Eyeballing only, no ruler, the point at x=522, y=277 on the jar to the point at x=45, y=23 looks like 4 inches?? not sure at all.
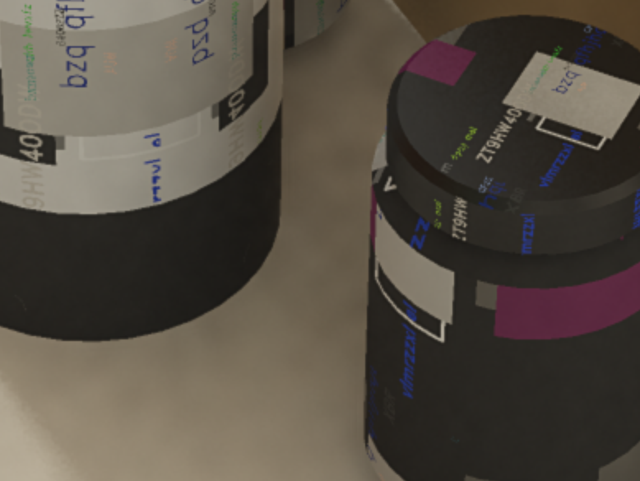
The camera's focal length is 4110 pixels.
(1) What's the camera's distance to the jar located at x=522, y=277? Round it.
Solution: about 33 inches
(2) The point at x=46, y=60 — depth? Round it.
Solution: about 34 inches
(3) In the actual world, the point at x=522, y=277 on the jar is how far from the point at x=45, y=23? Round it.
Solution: about 5 inches
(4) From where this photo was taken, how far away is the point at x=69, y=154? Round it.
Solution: about 35 inches
